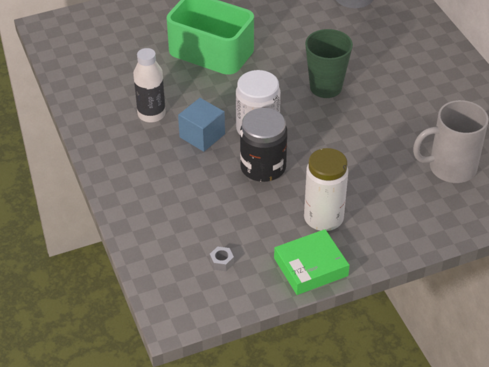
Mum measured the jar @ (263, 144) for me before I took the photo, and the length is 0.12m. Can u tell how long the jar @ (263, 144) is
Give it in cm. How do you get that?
Physical size ≈ 12.0 cm (from the question)
So the length is 12.0 cm.
